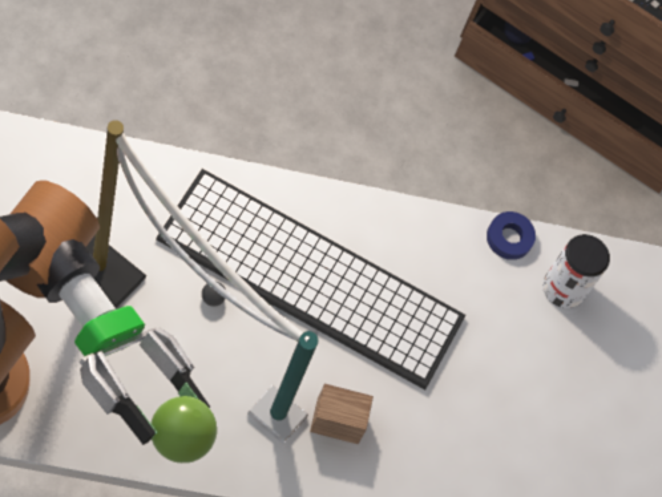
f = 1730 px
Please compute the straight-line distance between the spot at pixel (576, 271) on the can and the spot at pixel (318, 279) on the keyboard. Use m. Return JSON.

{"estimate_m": 0.36}

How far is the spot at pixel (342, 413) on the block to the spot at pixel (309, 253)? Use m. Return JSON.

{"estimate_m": 0.26}

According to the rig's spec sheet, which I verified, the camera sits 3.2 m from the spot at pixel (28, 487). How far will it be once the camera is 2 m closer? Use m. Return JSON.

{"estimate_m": 1.2}

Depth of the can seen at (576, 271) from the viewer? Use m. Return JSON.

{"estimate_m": 2.44}

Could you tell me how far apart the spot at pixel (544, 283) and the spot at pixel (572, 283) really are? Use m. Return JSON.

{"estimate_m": 0.08}

